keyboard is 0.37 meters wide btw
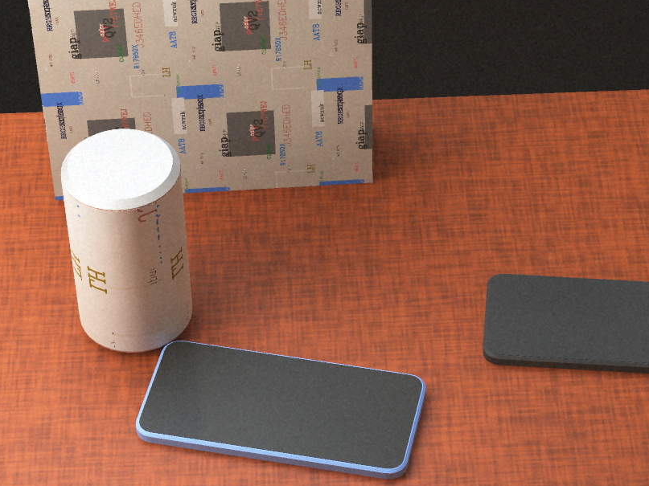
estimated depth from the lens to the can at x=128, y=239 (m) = 1.27
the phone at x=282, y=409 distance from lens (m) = 1.3
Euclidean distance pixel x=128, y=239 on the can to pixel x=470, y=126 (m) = 0.3
